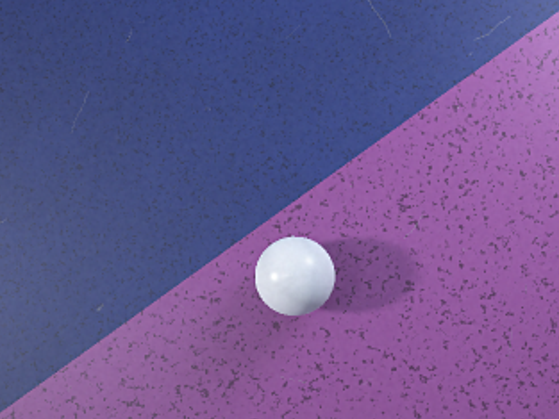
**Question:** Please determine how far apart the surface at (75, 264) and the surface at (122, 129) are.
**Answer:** 0.083 metres

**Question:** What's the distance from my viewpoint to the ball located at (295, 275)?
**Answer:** 0.297 metres

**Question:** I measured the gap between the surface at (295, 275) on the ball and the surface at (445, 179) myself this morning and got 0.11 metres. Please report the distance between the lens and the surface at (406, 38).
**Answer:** 0.353 metres

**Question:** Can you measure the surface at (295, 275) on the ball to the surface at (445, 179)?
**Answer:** 0.11 metres

